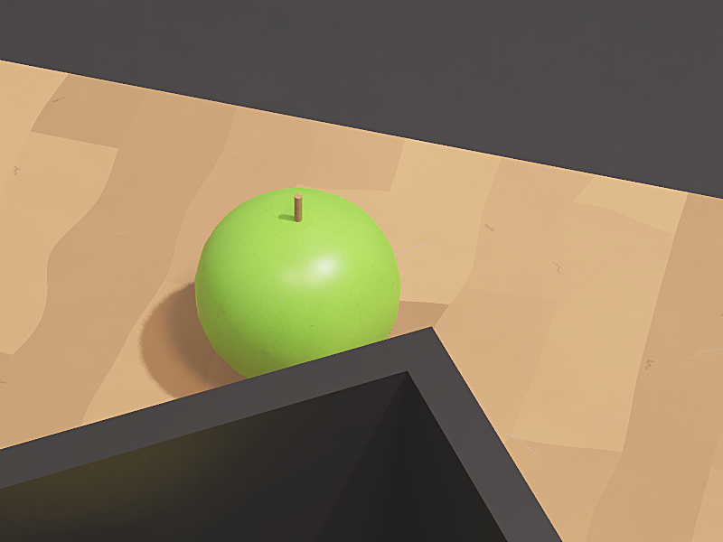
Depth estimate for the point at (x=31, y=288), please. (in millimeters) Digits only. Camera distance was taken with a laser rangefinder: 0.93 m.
930
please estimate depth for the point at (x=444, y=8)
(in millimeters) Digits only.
2258
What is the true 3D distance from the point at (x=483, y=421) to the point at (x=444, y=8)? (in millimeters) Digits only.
1596
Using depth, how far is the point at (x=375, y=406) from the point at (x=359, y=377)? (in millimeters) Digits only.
13
